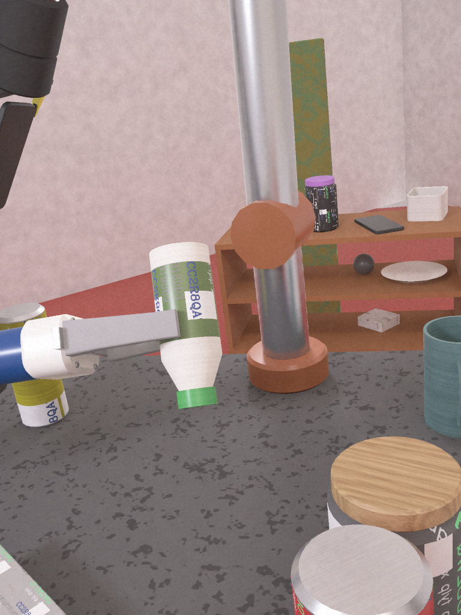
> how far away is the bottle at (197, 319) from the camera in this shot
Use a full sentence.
Seen from the camera, the bottle at (197, 319) lies at a depth of 0.472 m.
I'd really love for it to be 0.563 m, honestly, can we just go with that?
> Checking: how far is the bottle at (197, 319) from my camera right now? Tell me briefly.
The camera depth at the bottle at (197, 319) is 0.472 m.
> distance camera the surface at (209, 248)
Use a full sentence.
In camera coordinates, the surface at (209, 248) has a depth of 4.212 m.
